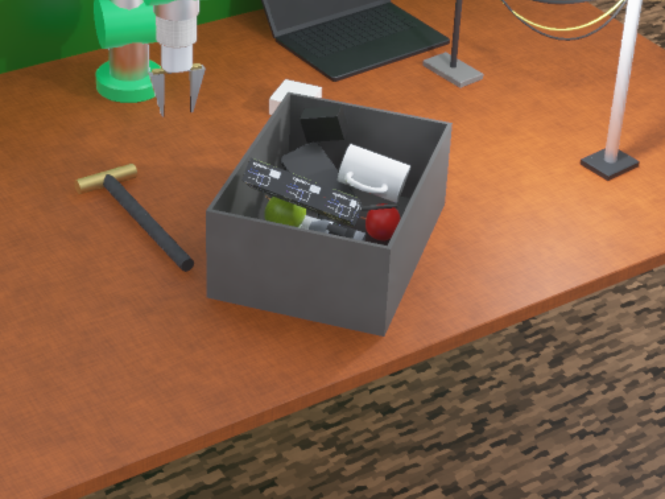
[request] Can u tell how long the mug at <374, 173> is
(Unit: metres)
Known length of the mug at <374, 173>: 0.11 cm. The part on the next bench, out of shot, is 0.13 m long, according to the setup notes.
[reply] Roughly 0.11 m. The 0.11 cm figure must have the wrong number or unit.
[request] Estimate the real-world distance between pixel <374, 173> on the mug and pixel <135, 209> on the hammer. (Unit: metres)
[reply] About 0.42 m.
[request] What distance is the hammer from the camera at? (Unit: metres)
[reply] About 2.72 m.
